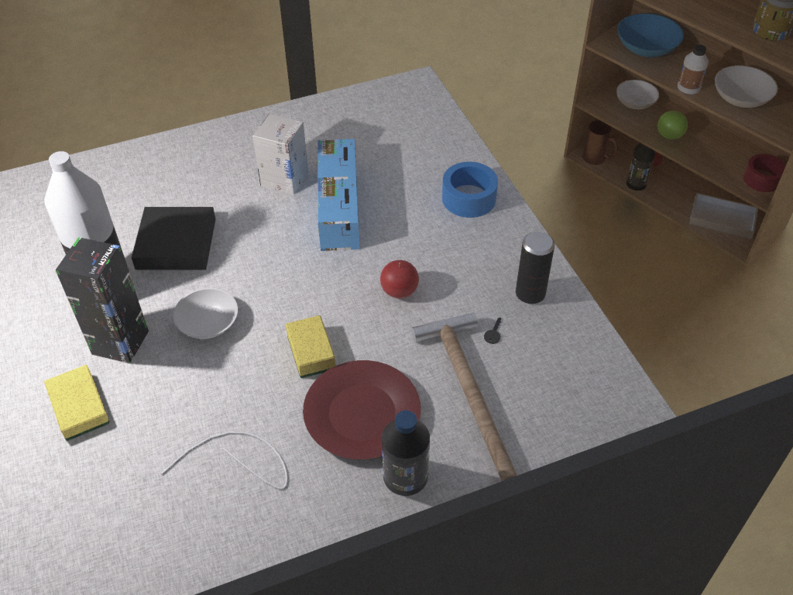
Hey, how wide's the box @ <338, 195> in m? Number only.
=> 0.07
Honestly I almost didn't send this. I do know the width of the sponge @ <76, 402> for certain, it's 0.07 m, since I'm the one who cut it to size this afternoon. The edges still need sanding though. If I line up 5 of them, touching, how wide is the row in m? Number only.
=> 0.35
